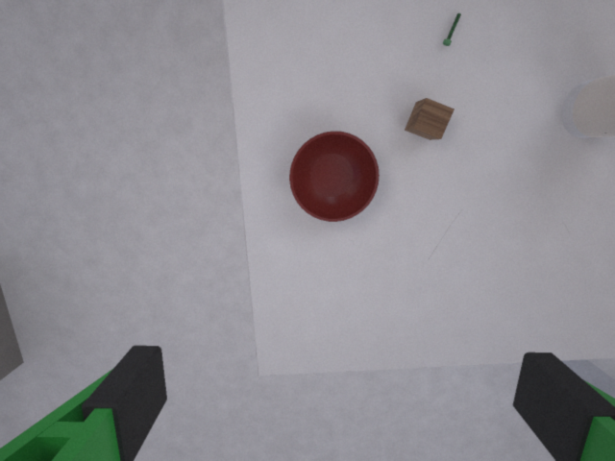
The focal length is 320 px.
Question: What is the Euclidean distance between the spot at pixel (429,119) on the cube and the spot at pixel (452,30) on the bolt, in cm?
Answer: 9.1 cm.

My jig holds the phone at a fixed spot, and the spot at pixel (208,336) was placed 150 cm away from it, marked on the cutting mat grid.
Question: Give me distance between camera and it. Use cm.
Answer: 150 cm.

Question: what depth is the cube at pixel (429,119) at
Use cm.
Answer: 32.2 cm.

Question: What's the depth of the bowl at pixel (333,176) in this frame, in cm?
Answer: 36 cm.

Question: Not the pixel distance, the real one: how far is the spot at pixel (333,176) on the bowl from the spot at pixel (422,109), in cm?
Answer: 11 cm.

